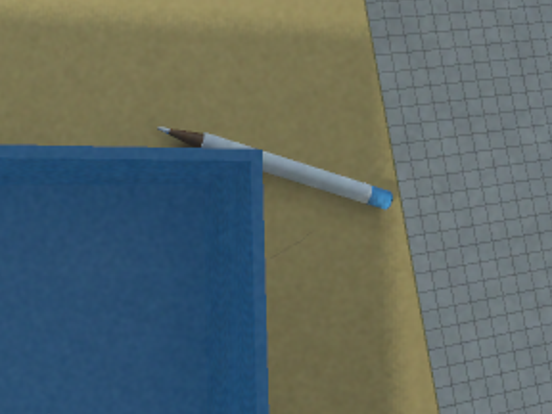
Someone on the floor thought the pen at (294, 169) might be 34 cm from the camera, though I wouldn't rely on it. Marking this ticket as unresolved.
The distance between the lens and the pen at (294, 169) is 43 cm.
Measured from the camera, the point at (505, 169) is 126 cm away.
